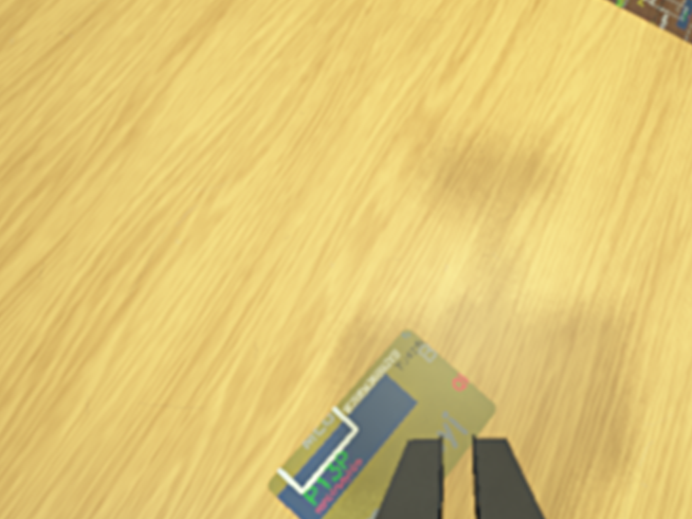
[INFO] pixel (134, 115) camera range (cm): 31
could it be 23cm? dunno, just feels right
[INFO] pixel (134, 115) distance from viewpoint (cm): 31
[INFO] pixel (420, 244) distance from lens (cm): 30
